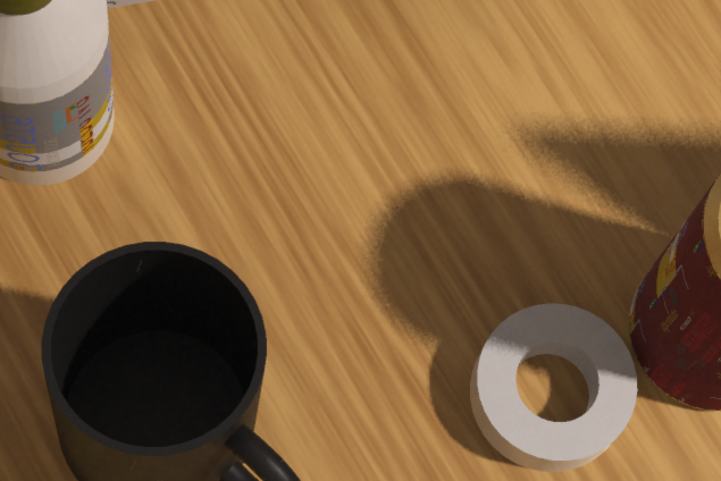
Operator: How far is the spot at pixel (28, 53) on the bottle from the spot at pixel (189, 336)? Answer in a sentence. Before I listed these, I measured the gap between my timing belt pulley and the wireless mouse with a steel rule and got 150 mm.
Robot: They're about 135 mm apart.
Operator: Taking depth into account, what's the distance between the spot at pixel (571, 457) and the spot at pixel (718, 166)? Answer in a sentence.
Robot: My estimate is 146 mm.
